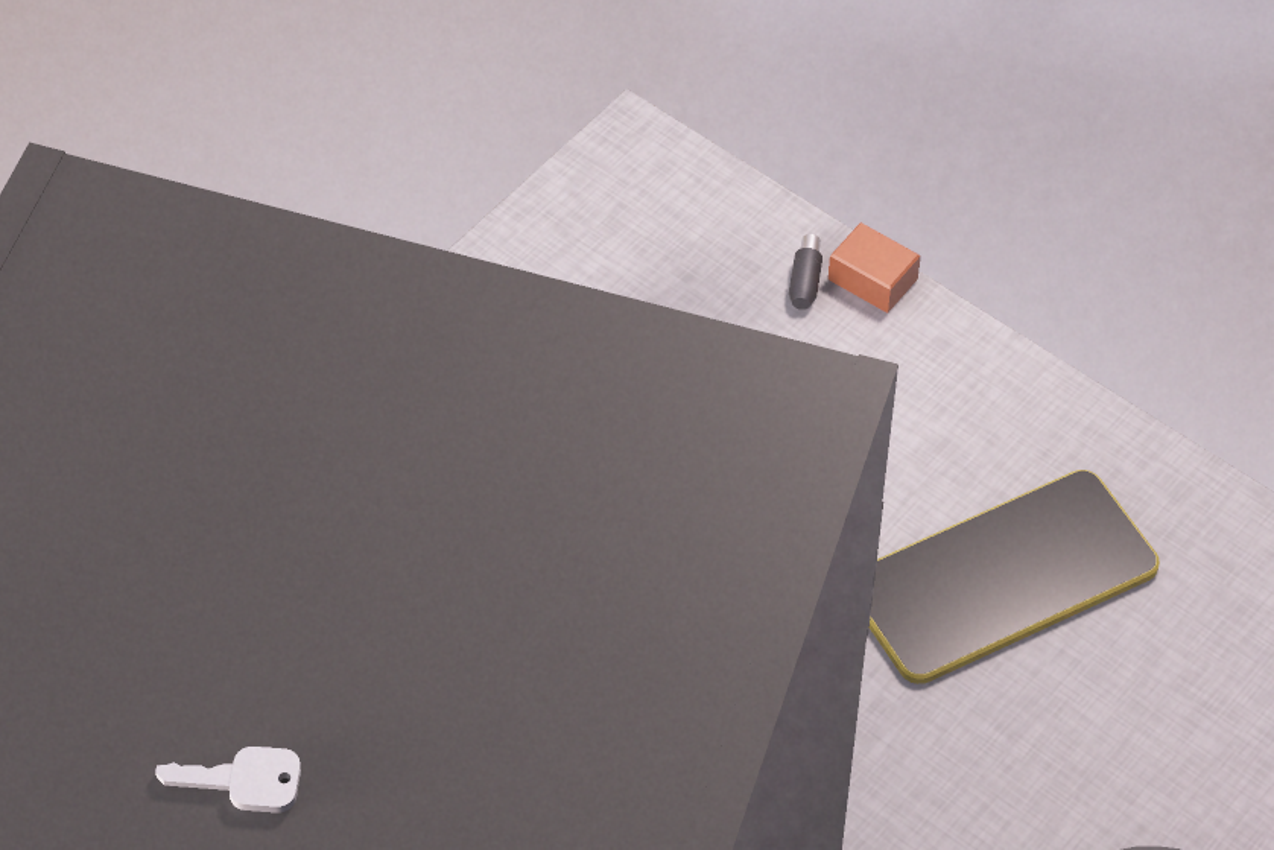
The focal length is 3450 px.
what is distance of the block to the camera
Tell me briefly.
Close to 1953 millimetres.

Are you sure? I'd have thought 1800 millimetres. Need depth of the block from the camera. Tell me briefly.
About 1953 millimetres from the camera.

